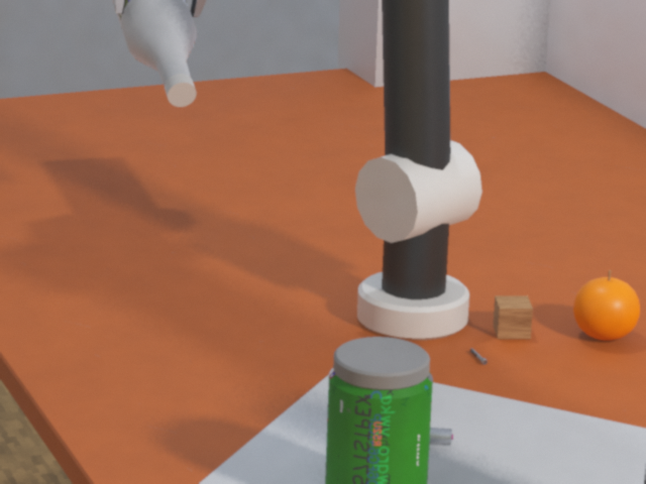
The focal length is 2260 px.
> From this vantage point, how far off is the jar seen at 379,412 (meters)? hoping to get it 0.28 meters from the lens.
Approximately 1.8 meters.
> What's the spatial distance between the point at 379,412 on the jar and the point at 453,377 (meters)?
Straight line: 0.34 meters.
